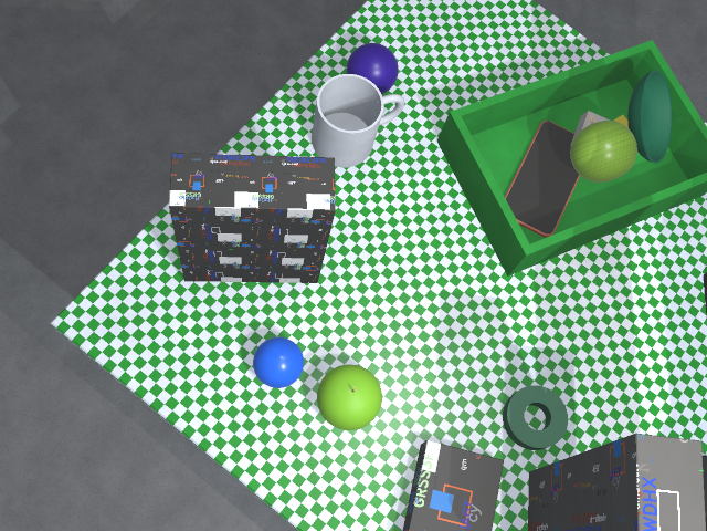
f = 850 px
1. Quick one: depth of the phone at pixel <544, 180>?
109 cm
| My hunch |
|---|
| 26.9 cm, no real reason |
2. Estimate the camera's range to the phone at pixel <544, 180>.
109 cm
